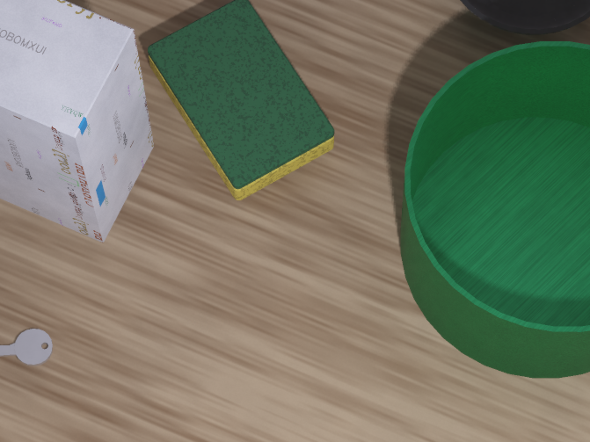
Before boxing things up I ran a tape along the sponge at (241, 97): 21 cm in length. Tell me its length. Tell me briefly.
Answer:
The true length of the sponge at (241, 97), not its pixel size, is 21 cm.
